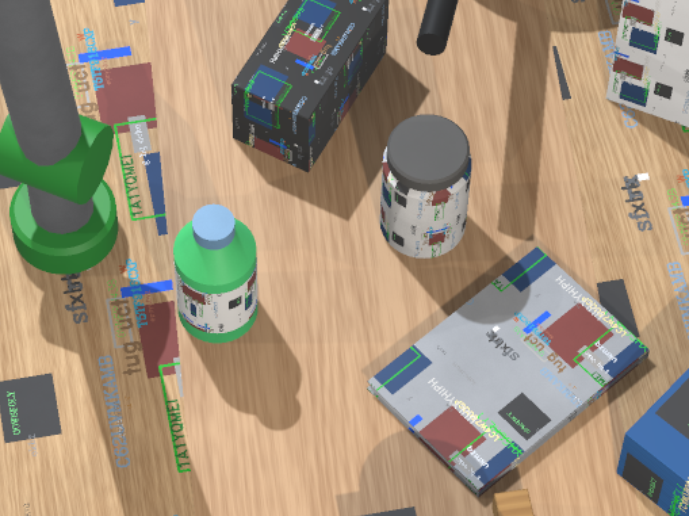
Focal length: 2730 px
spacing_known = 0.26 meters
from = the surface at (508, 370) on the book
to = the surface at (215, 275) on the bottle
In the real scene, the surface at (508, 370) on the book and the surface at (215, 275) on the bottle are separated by 0.26 meters, point to point.
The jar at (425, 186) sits 2.23 meters from the camera.
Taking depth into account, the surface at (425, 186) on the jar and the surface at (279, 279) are 0.17 meters apart.
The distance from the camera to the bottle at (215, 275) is 2.2 meters.
